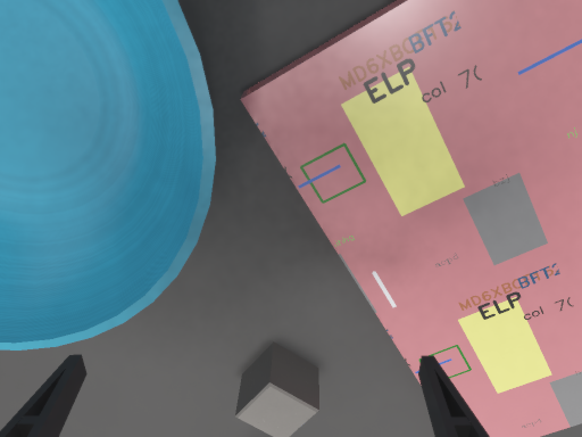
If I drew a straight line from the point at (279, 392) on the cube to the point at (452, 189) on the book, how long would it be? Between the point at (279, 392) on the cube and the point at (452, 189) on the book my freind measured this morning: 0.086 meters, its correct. 0.086 meters
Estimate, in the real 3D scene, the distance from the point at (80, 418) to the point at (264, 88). 0.161 meters
